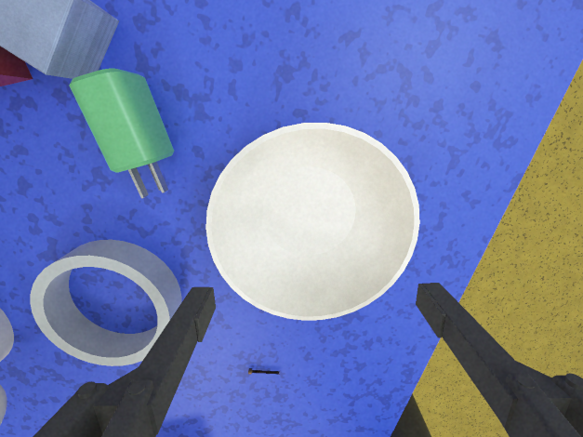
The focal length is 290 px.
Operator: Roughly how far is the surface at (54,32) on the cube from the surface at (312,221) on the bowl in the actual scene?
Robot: 16.4 cm
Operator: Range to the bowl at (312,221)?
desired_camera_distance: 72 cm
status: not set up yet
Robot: 19.8 cm
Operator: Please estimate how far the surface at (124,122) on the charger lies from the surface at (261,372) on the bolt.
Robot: 21.6 cm
